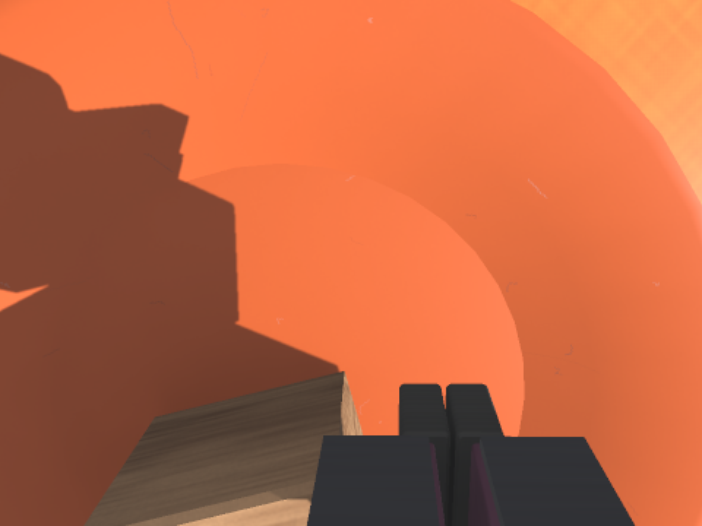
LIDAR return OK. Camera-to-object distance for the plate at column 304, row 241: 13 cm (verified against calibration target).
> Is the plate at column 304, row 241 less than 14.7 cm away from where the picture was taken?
yep
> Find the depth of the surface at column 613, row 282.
12.2 cm
